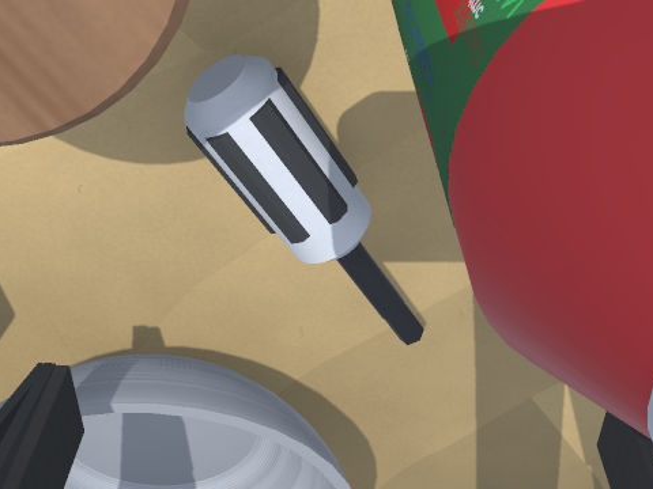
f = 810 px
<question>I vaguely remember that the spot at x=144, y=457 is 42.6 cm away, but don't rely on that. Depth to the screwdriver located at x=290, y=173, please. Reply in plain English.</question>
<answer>13.6 cm.</answer>
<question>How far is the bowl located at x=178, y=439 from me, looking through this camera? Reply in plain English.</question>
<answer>Close to 20.6 cm.</answer>
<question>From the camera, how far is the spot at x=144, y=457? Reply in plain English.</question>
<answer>I'd say 21 cm.</answer>
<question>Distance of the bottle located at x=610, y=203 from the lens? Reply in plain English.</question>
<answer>It's roughly 6.1 cm from the lens.</answer>
